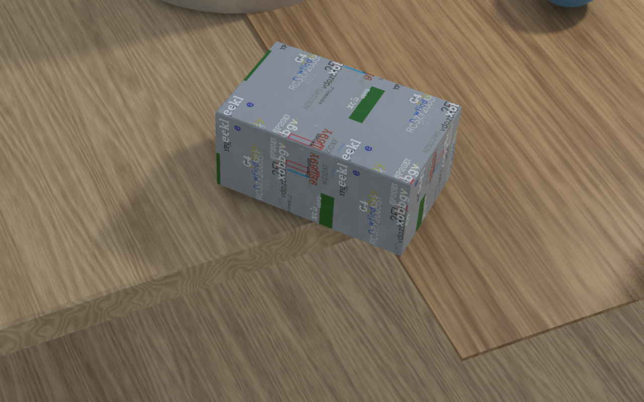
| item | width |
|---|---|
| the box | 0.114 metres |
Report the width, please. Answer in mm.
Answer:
114 millimetres.
